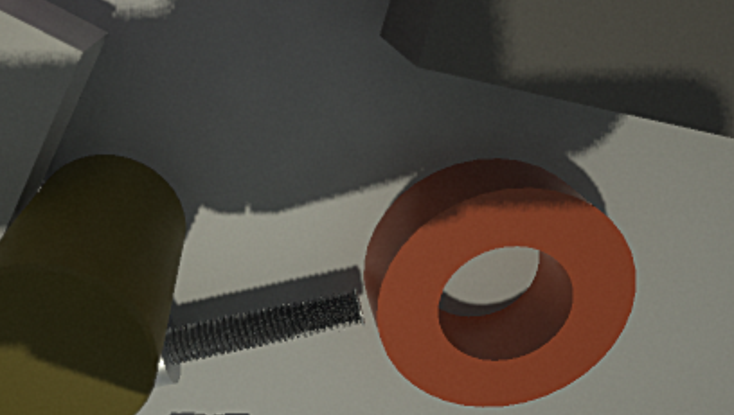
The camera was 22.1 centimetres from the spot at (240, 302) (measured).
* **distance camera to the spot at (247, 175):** 20.2 centimetres
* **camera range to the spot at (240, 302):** 22.1 centimetres
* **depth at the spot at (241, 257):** 21.4 centimetres
